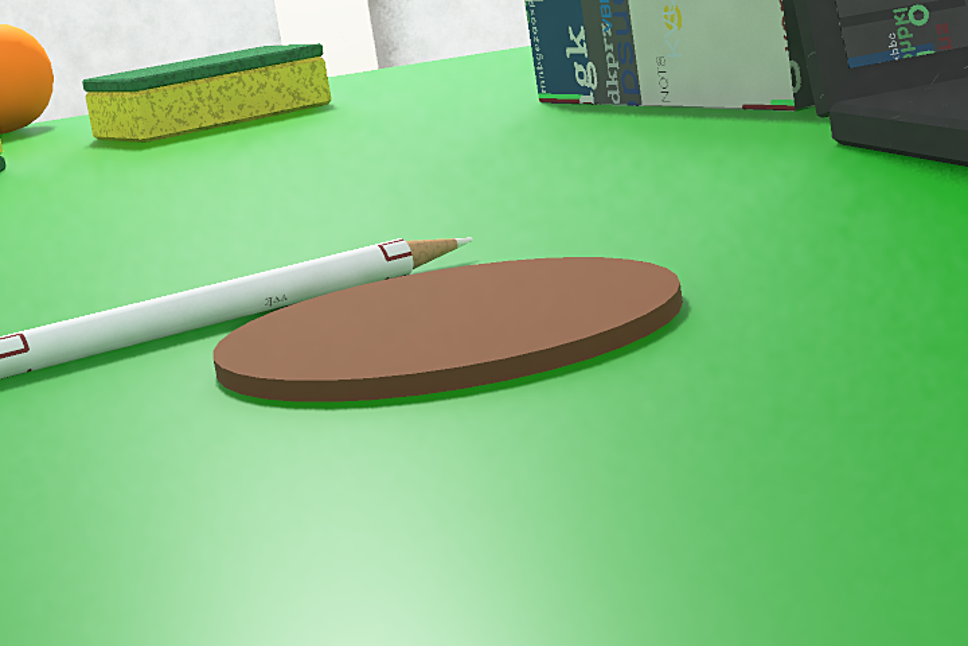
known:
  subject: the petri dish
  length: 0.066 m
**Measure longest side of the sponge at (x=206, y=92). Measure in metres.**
0.114

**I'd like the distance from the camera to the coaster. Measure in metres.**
0.353

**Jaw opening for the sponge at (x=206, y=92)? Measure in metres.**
0.032

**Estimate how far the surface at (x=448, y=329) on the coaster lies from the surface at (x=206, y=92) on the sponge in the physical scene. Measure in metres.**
0.529

